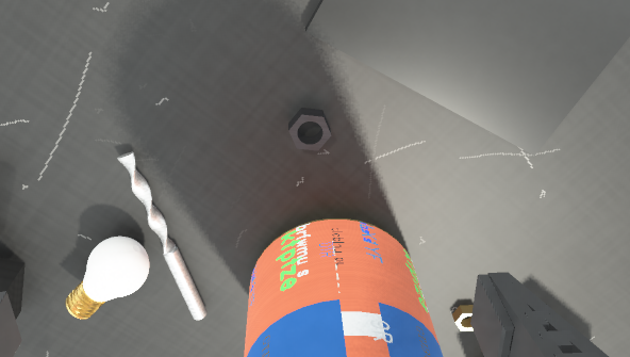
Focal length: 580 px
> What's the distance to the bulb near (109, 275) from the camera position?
20.4 cm
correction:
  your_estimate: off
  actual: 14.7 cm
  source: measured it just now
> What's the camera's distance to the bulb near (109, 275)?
14.7 cm
